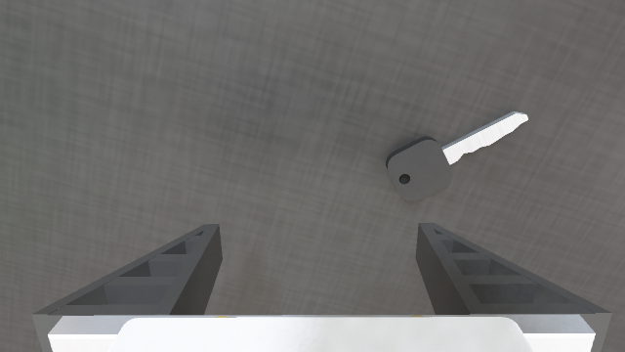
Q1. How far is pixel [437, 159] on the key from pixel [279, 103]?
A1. roughly 58 millimeters

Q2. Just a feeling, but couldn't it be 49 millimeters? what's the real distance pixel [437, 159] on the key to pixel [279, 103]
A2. roughly 58 millimeters

